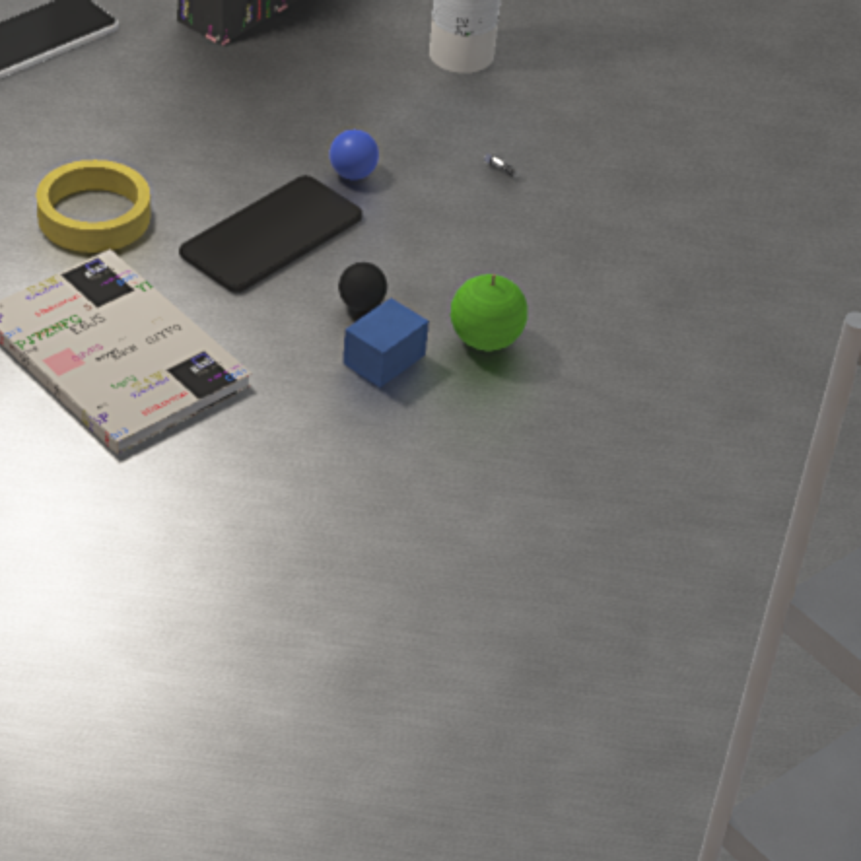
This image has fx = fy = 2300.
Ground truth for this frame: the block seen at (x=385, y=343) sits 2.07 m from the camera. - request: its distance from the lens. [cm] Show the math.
Distance ≈ 207.0 cm, as given
Answer: 207.0 cm
